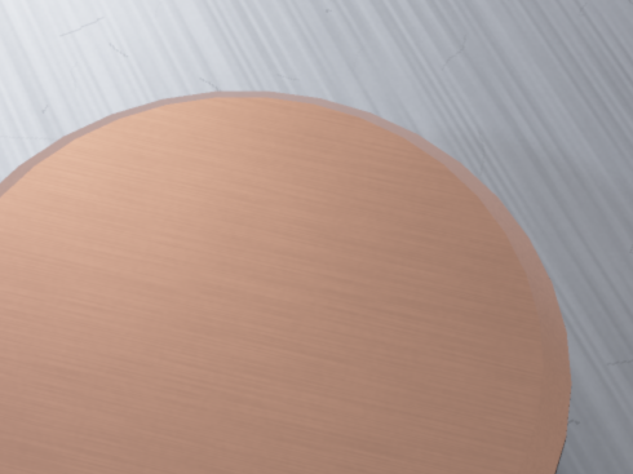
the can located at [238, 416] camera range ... 21.5 cm
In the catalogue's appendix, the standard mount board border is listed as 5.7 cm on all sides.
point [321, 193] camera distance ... 23.2 cm
